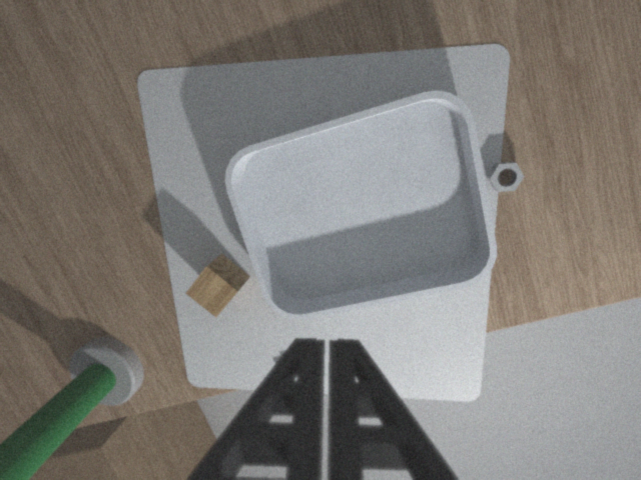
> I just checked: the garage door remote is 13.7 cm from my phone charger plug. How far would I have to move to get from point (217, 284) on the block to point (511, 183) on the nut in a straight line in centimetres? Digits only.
30.4
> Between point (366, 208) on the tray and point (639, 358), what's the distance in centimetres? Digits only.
133.4
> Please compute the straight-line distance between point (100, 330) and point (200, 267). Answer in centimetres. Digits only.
17.2
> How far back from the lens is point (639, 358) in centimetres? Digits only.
120.3
